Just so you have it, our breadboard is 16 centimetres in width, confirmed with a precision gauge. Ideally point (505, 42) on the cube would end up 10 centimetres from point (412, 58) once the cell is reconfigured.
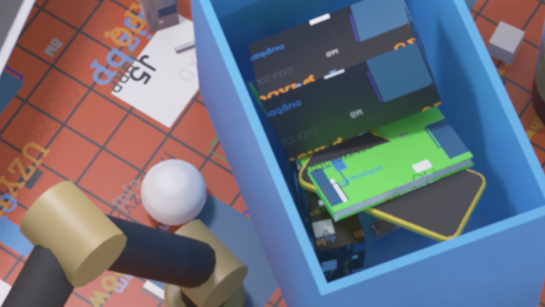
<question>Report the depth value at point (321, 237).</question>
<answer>Along the camera's viewing axis, point (321, 237) is 209 centimetres out.</answer>
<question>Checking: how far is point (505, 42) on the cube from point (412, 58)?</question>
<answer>The straight-line distance between point (505, 42) on the cube and point (412, 58) is 24 centimetres.</answer>
